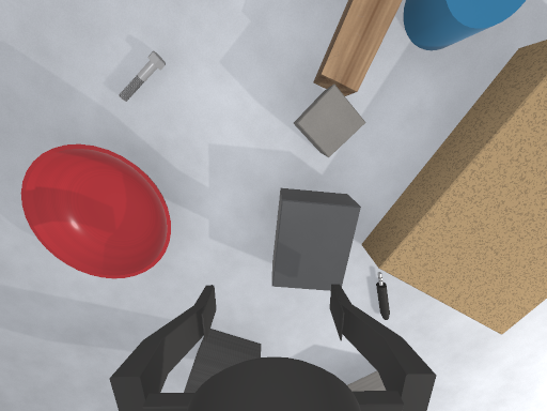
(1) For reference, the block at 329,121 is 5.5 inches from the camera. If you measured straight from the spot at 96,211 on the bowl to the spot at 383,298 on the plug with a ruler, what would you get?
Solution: Approximately 10.5 inches.
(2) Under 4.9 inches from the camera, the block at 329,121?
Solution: No.
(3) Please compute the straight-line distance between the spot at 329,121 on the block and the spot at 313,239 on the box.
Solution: Approximately 3.2 inches.
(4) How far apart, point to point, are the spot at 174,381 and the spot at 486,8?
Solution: Approximately 16.1 inches.
